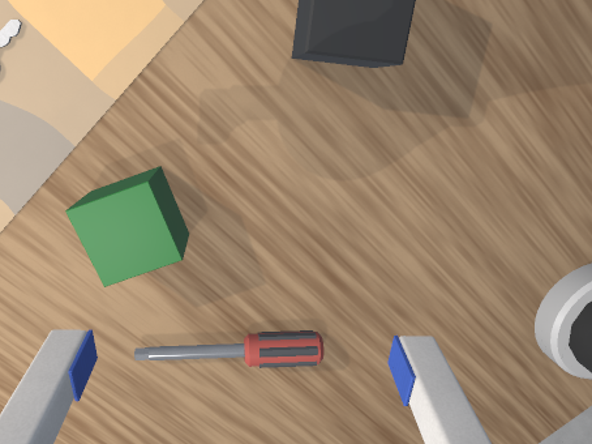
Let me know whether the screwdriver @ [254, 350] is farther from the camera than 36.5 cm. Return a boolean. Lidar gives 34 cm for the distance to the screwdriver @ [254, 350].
False

